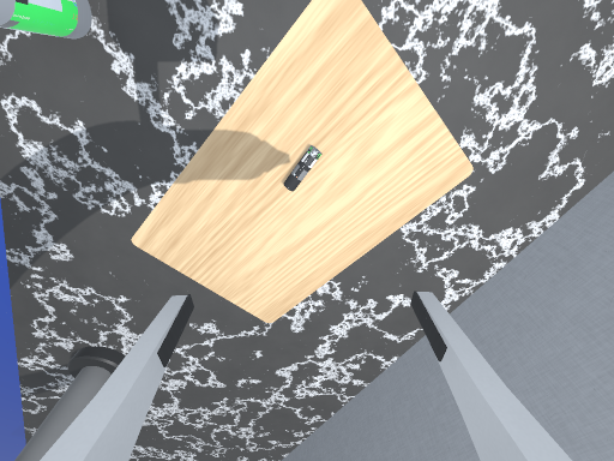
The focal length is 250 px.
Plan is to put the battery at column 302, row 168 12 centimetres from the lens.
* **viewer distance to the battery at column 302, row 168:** 25.9 centimetres
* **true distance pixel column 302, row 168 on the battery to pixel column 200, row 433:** 68.3 centimetres
